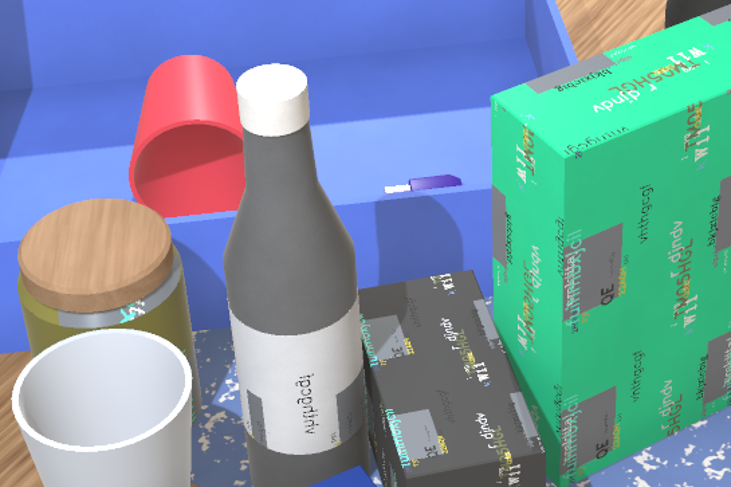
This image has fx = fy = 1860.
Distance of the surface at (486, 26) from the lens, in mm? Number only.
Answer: 1220
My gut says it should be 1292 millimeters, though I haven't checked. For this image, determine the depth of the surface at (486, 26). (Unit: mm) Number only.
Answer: 1220
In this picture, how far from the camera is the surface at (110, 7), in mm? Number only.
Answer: 1181
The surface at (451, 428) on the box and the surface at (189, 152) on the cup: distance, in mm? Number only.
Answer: 343
